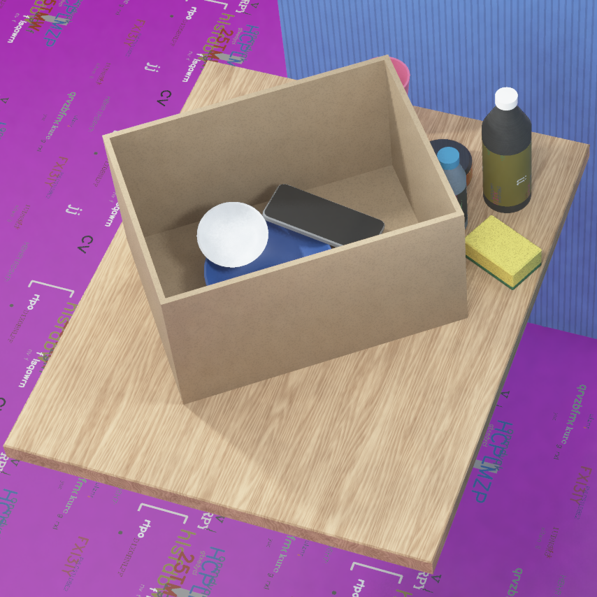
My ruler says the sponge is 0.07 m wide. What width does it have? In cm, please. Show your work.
True size = 7.0 cm (given)
So the width is 7.0 cm.
